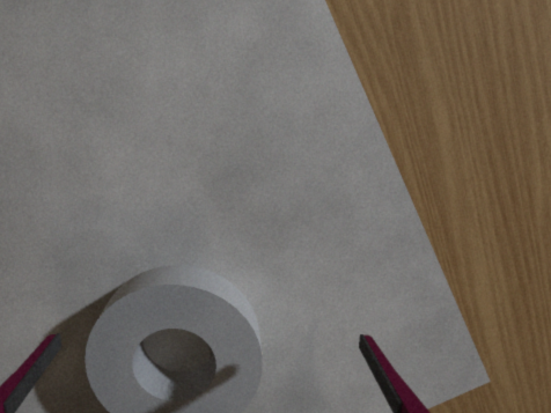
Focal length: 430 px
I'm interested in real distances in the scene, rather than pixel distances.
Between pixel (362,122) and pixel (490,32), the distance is 0.053 m.
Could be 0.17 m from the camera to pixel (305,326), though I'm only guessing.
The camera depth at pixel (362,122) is 0.165 m.
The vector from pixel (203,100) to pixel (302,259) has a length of 0.073 m.
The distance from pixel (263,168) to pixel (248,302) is 0.055 m.
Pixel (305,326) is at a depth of 0.183 m.
